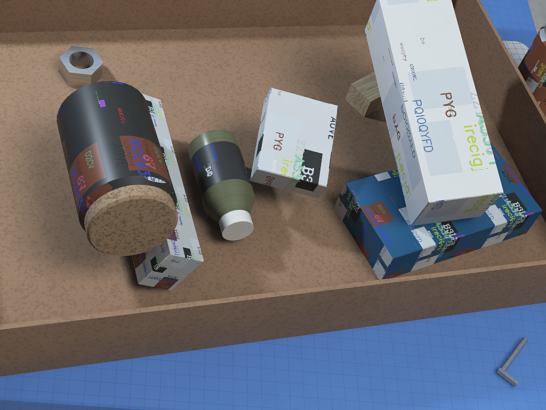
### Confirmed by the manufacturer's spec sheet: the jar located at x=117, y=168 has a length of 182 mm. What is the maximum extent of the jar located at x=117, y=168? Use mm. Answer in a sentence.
It's 182 mm long.

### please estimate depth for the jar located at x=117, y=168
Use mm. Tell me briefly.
Depth: 910 mm.

